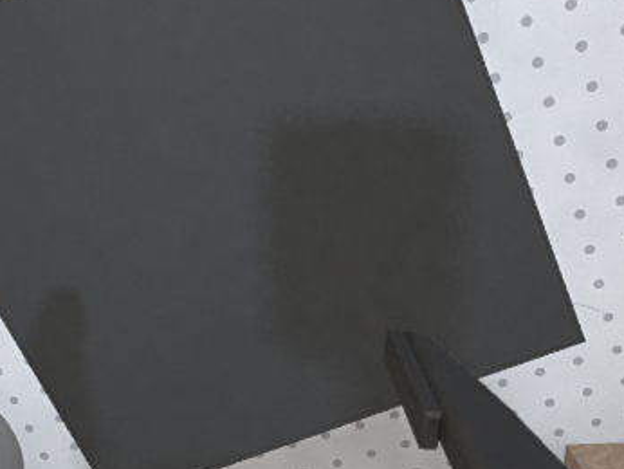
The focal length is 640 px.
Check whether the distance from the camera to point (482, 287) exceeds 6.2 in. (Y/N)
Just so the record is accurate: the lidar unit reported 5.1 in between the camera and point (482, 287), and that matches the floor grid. N.
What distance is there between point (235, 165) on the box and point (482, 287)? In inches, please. About 2.1 in.
